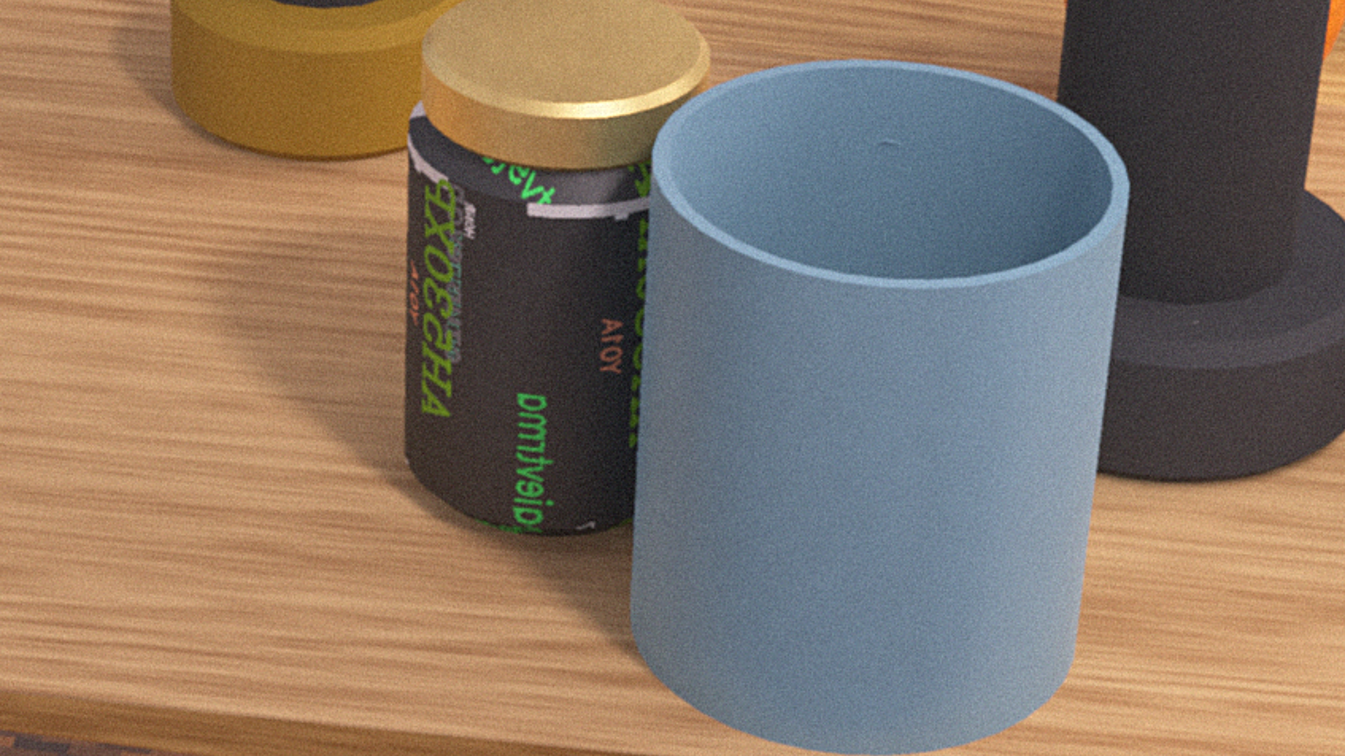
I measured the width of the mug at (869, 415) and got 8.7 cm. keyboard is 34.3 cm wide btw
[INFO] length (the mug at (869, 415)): 13.6 cm
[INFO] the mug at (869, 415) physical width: 8.7 cm
